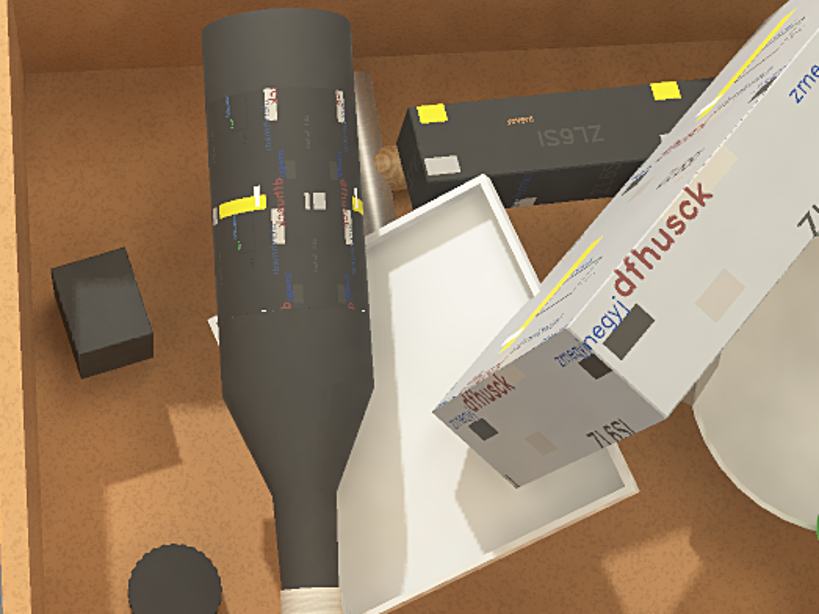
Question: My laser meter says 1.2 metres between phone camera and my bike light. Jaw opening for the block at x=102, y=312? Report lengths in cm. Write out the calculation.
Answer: Distance from the camera ≈ 133.5 cm
Opposite edges: (65, 324), (141, 300)
Span in pixels = √((141 − 65)² + (324 − 300)²) = 80 px
Focal length ≈ 2510 px
Actual span = distance from the camera × span in pixels ÷ focal length = 133.5 × 80 ÷ 2510 = 4.3 cm
